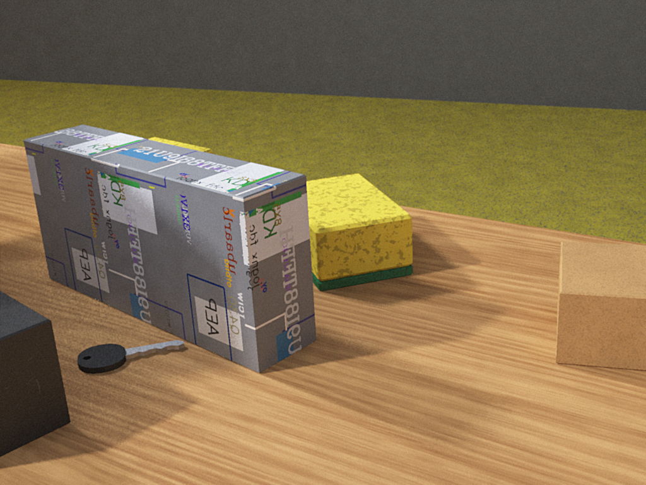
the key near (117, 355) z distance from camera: 16.9 inches
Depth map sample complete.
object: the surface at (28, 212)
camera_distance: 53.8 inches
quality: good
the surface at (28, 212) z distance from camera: 53.8 inches
